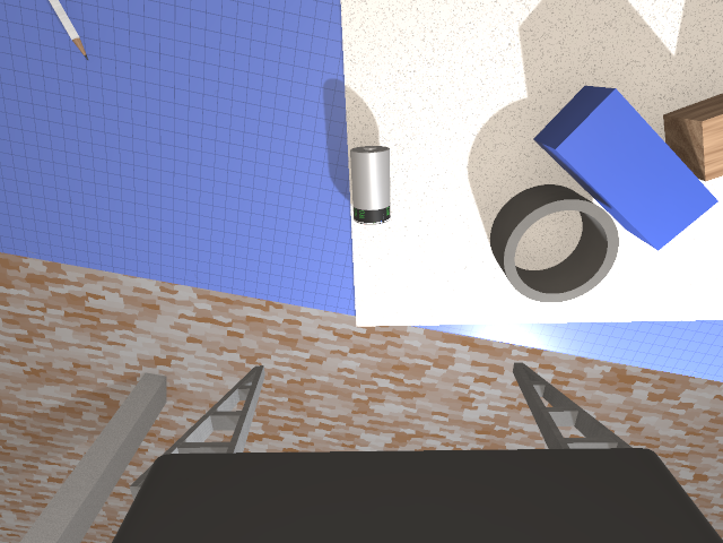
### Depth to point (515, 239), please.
36 centimetres.

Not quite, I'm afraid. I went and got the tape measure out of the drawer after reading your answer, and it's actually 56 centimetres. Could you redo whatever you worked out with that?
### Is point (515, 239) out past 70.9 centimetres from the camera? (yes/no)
No.

